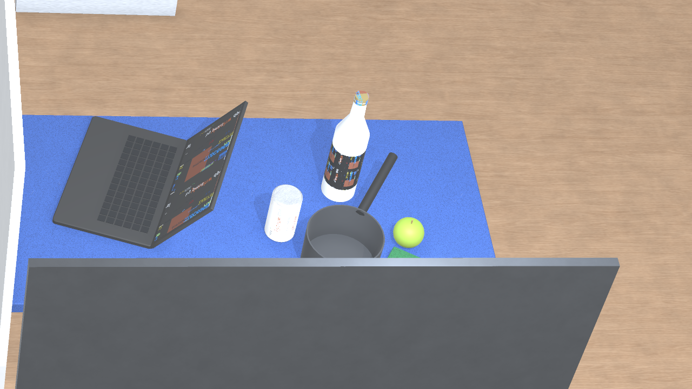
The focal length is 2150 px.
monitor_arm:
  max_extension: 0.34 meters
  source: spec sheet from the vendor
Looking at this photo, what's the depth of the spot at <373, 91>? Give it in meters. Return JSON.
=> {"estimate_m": 6.07}
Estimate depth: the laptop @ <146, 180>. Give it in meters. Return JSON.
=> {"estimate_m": 4.69}
